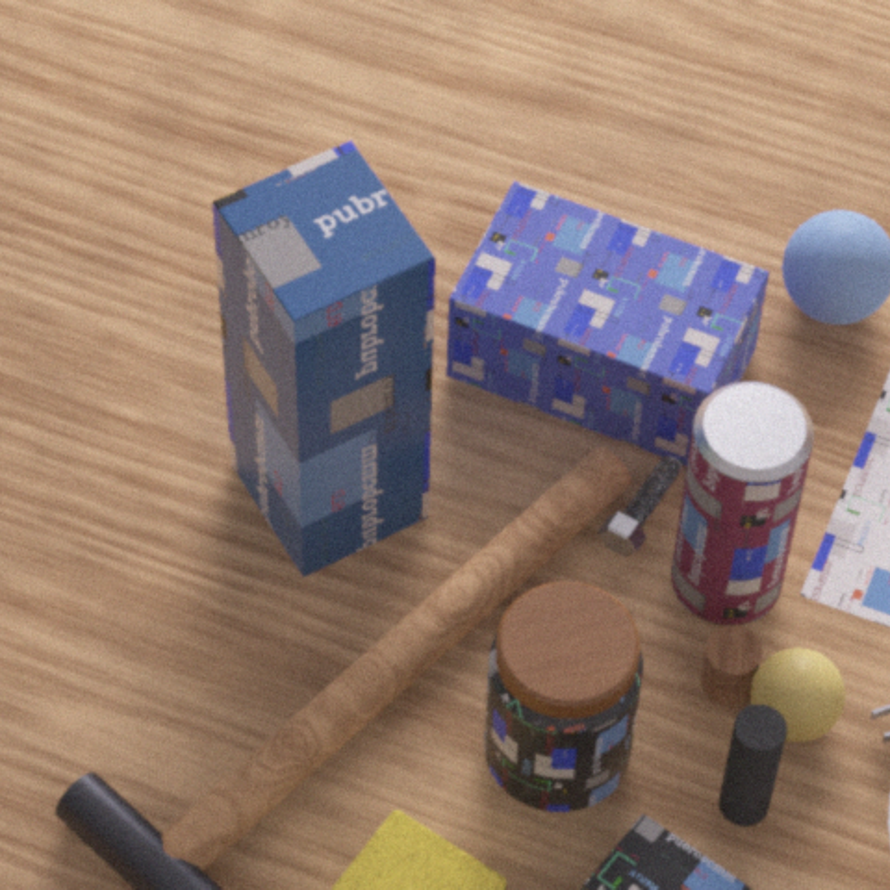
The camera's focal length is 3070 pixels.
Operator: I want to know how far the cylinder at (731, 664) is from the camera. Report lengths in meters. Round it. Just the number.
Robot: 1.4
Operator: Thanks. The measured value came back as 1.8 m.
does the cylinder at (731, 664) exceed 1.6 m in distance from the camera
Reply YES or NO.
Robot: YES
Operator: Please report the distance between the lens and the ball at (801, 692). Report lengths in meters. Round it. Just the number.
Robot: 1.8
